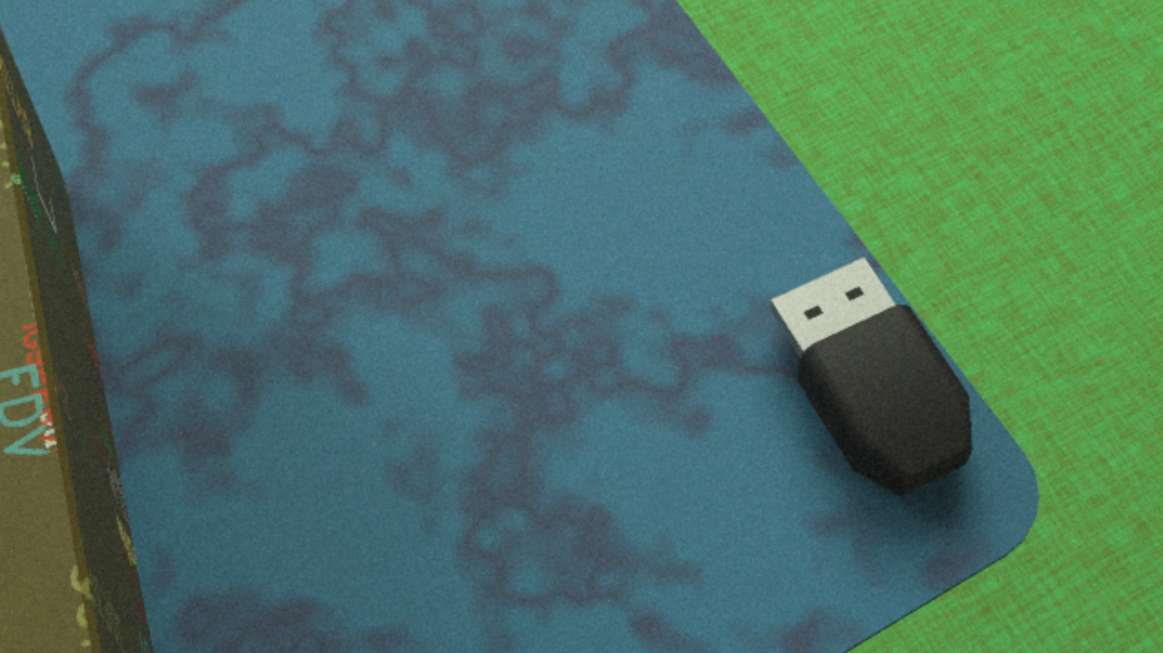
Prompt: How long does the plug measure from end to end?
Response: 0.03 meters.

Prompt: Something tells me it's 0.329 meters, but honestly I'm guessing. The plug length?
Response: 0.03 meters.

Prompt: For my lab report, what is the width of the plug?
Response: 0.017 meters.

